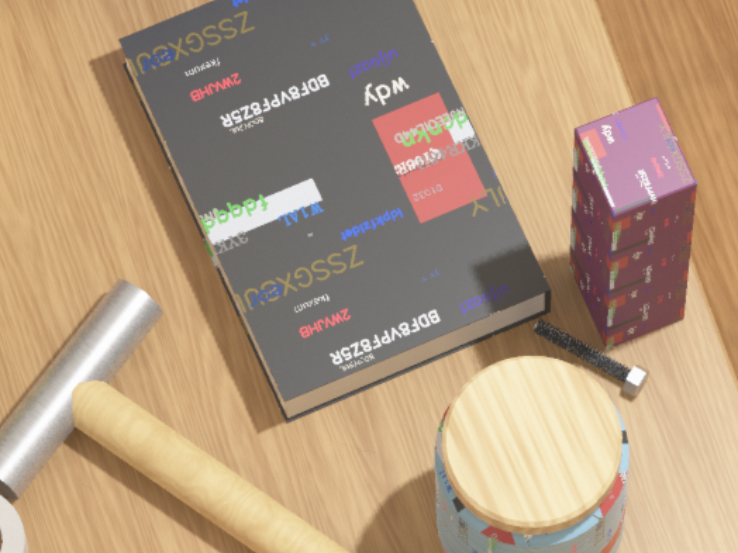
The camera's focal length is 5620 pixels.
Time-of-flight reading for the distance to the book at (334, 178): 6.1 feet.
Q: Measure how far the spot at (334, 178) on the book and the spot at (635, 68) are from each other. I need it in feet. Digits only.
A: 2.4
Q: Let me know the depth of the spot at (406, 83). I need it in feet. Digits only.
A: 6.1
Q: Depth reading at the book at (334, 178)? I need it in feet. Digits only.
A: 6.1
